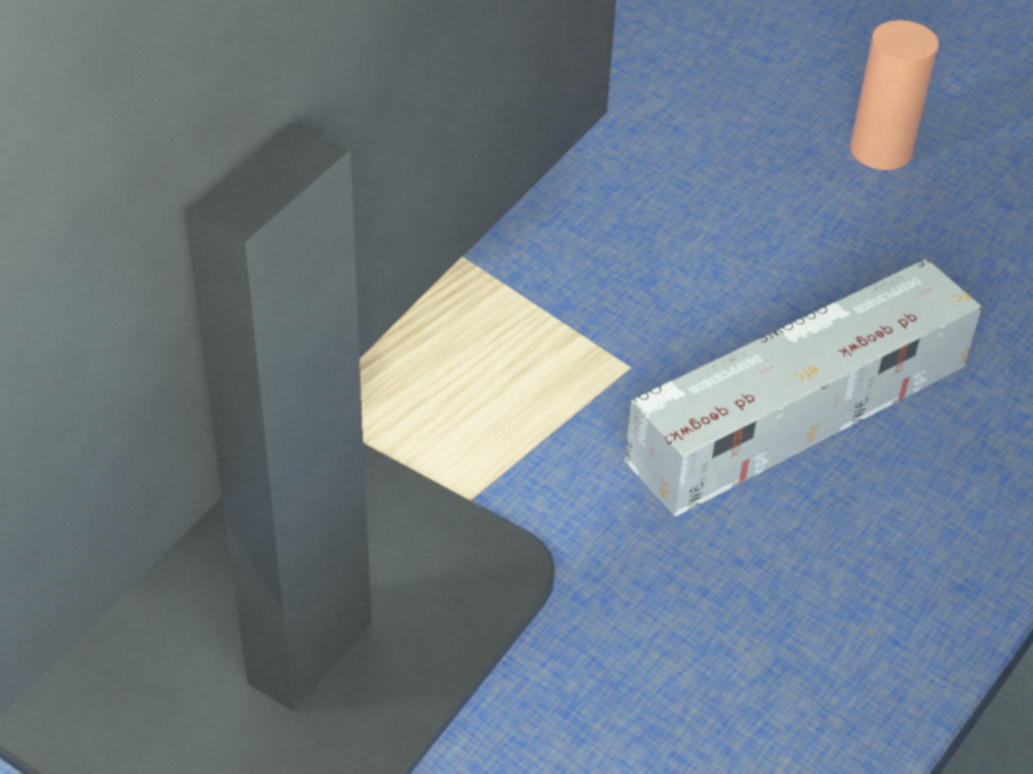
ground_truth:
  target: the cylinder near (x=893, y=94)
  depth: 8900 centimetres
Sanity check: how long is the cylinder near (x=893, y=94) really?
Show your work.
8900 centimetres can't be right, so I'll go by the picture.
Depth: about 101.8 cm
Edge pixels: (875, 168), (910, 21)
Apparent size = sqrt((910 - 875)^2 + (168 - 21)^2) = 151 px
Focal length: about 1830 px
Real size = depth * apparent size / focal length = 101.8 * 151 / 1830 = 8.4 cm
